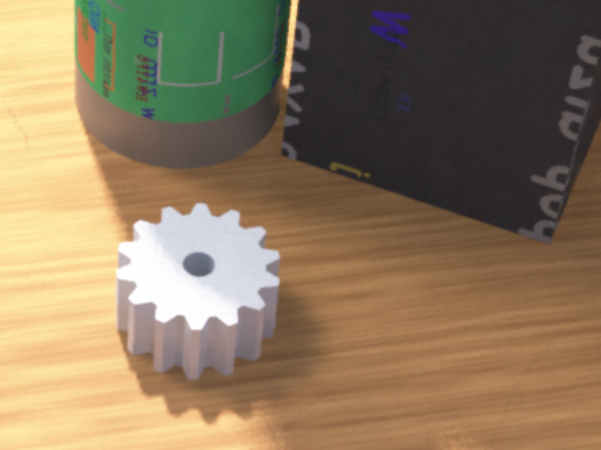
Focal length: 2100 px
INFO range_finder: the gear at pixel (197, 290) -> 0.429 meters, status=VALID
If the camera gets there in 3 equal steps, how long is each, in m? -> 0.143 meters
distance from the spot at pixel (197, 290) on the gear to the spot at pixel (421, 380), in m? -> ~0.051 meters
